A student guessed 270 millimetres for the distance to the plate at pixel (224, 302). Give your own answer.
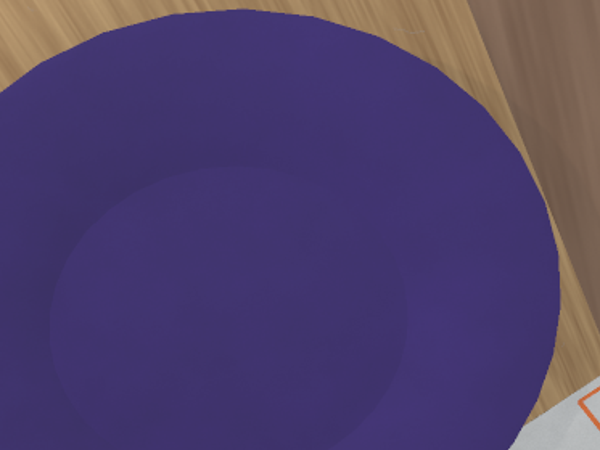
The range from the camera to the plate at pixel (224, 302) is 206 millimetres.
